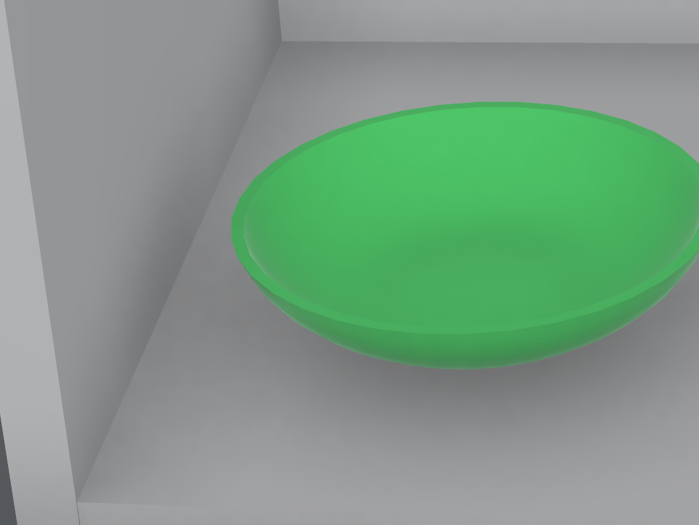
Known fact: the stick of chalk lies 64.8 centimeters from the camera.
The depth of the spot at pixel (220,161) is 78.9 centimeters.
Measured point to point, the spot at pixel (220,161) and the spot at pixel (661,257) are 13.5 centimeters apart.
